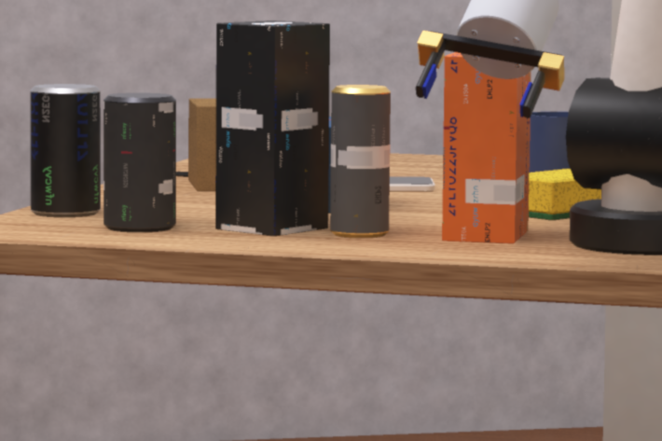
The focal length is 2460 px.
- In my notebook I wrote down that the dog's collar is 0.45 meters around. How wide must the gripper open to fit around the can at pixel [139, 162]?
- 0.06 meters
